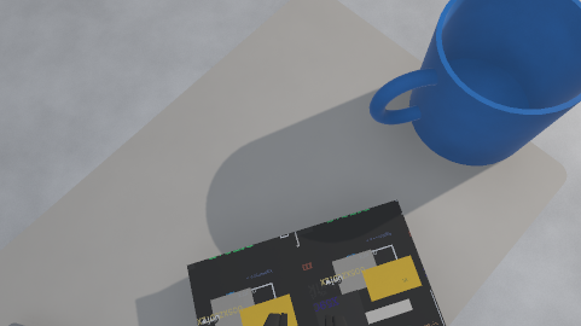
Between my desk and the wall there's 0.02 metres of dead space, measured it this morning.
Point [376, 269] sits 0.233 metres from the camera.
